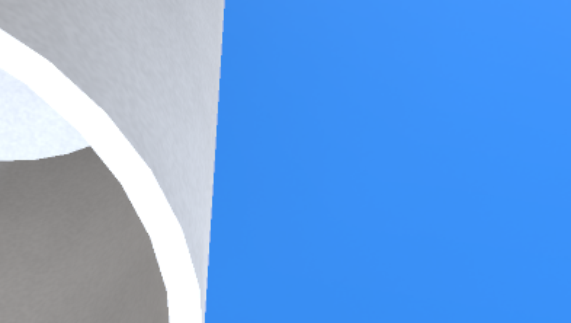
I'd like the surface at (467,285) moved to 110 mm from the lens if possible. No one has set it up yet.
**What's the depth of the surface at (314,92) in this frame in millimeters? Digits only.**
193

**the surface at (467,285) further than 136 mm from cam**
Yes.

